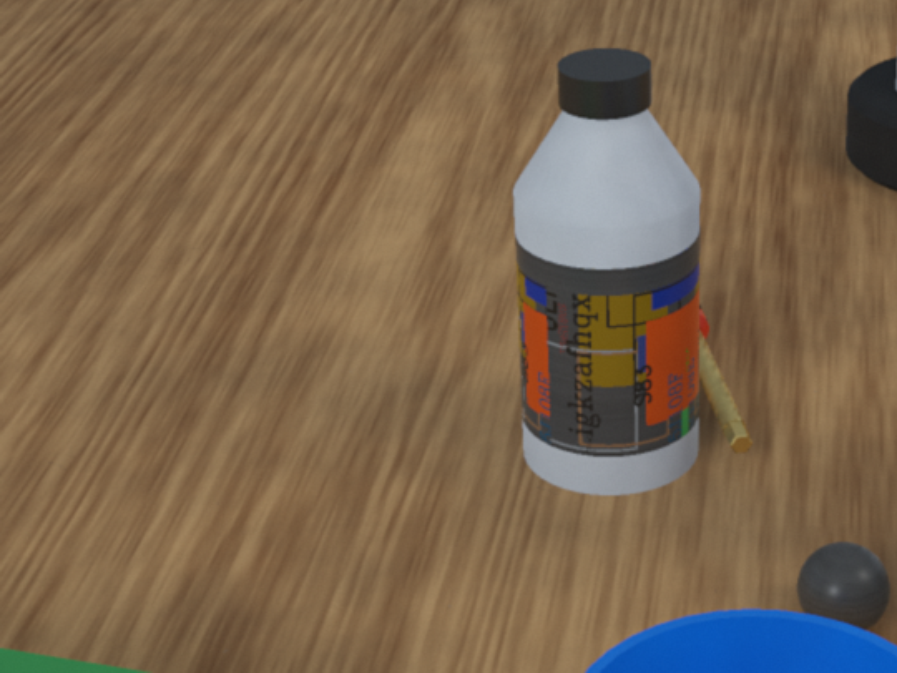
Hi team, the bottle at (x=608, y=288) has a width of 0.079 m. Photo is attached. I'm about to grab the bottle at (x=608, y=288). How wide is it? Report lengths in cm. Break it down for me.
True span ~ 7.9 cm (given)
There's nothing to calculate: the width is 7.9 cm.
